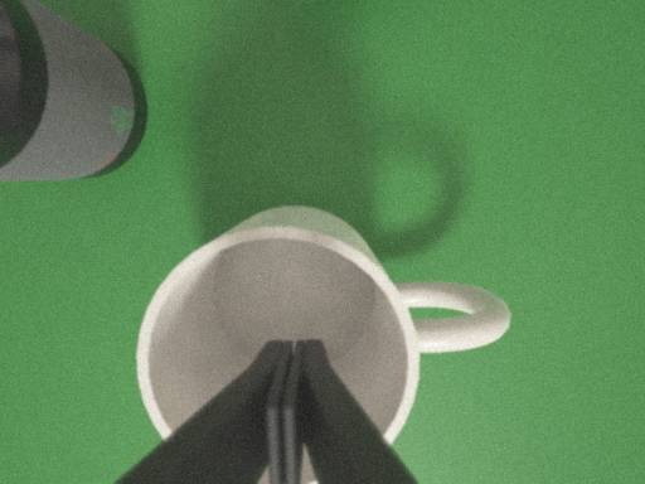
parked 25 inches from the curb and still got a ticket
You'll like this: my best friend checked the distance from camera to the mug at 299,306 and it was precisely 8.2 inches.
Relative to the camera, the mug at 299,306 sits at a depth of 8.2 inches.
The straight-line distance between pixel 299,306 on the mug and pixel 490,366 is 3.5 inches.
